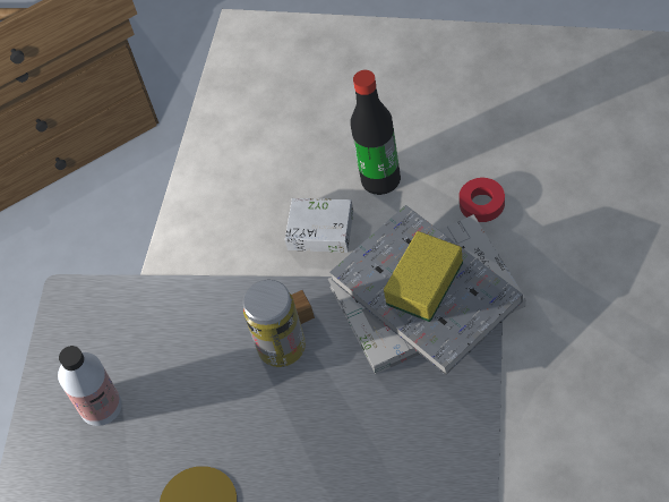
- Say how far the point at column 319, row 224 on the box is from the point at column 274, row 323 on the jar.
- 0.8 ft
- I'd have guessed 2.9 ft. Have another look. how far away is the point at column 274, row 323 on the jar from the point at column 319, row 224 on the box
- 0.8 ft
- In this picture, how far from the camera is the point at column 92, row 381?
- 5.7 ft
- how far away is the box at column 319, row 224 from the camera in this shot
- 6.3 ft
